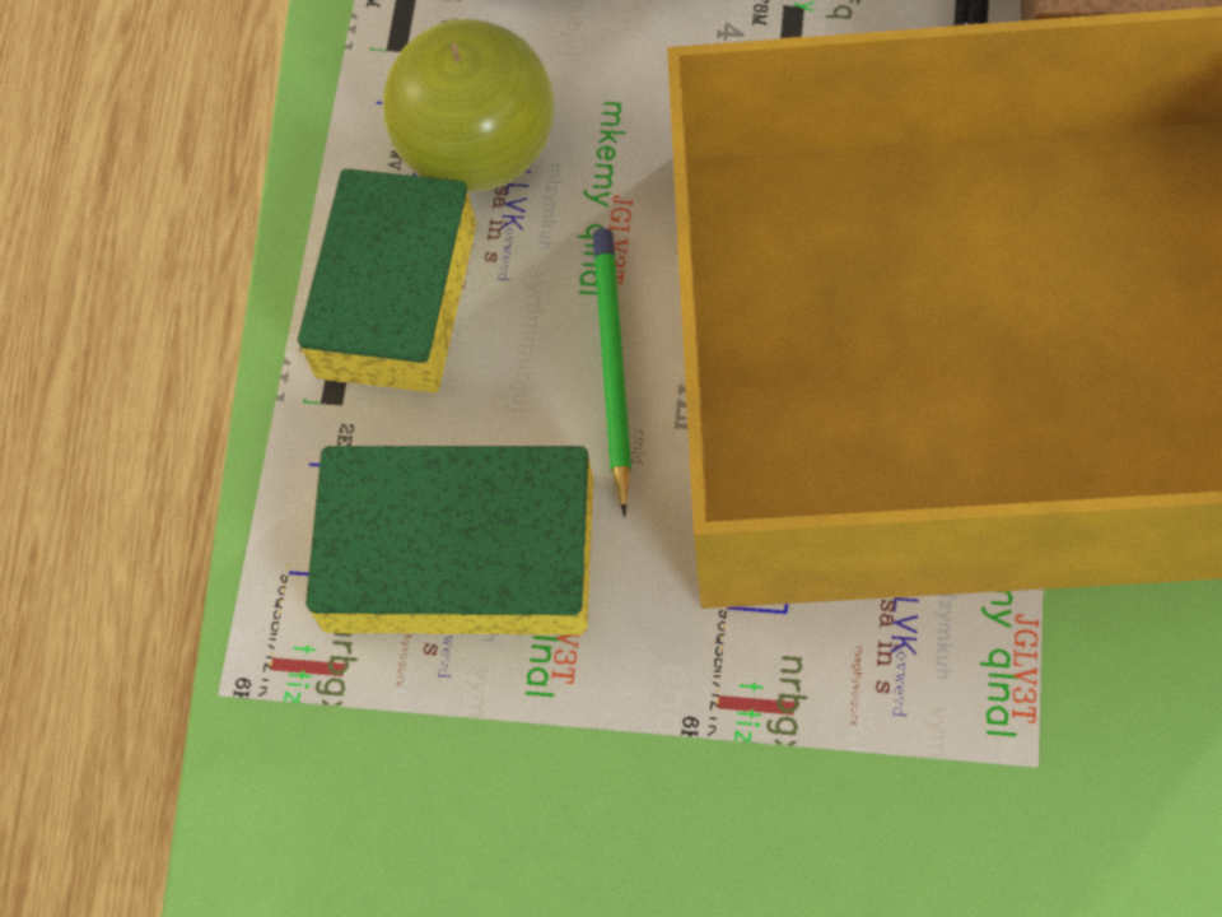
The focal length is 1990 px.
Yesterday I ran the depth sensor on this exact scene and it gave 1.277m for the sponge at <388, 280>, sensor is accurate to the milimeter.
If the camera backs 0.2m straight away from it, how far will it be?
Going by the figure you gave, it's 1.477m.
